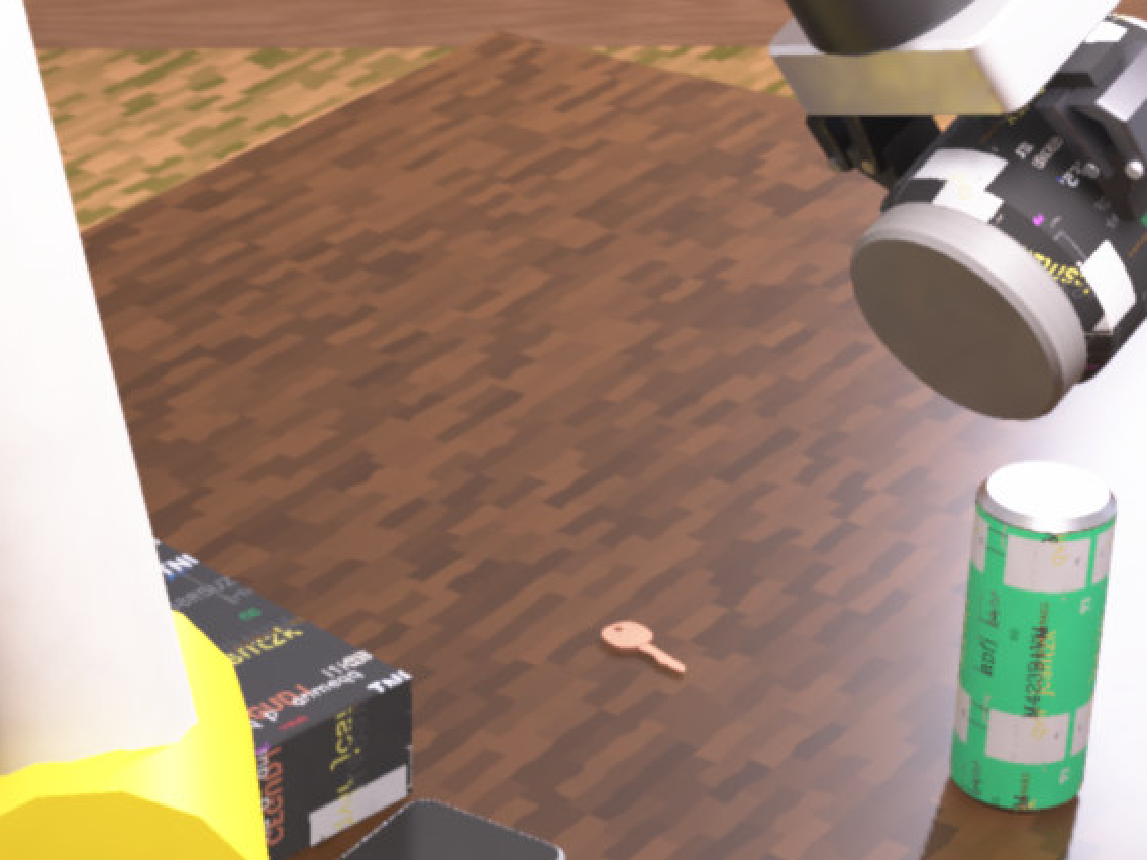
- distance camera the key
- The camera is 53.4 inches from the key.
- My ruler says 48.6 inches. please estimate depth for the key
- 48.6 inches from the camera.
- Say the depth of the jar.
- It's 30.2 inches away.
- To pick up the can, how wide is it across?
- 1.9 inches
